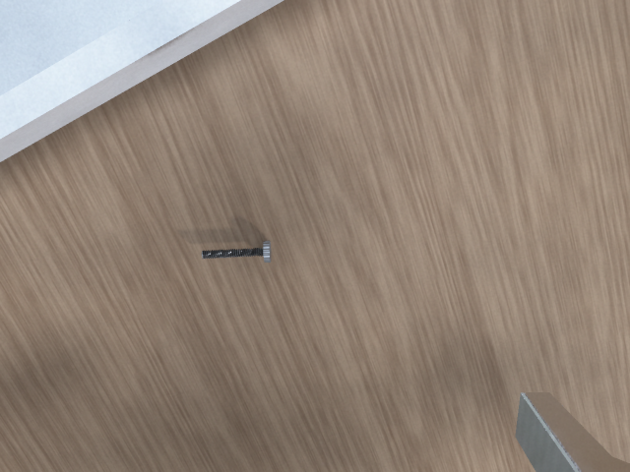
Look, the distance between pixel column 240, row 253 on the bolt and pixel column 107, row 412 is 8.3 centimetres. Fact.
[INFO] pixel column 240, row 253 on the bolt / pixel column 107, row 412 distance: 8.3 centimetres
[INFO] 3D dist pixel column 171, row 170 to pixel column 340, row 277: 6.6 centimetres
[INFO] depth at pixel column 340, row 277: 18.1 centimetres
